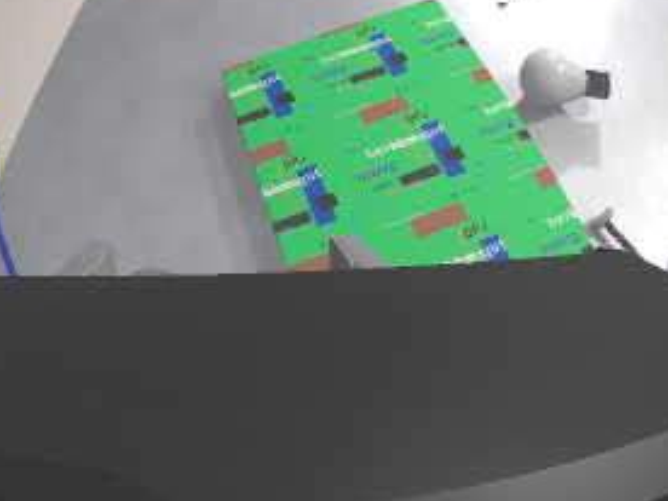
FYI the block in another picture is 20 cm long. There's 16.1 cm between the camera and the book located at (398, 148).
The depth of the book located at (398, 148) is 16.1 cm.
